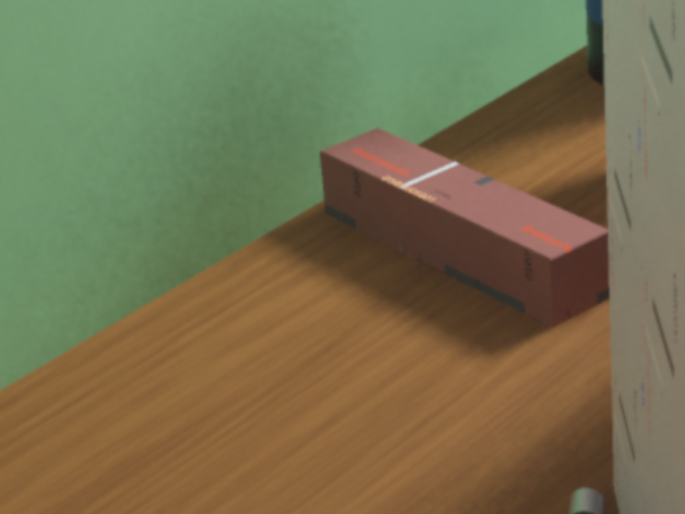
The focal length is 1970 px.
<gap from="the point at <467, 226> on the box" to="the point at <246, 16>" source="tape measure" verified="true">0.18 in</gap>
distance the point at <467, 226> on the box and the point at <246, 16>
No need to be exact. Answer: About 8 in, going by the photo. Is 0.18 in a typo?
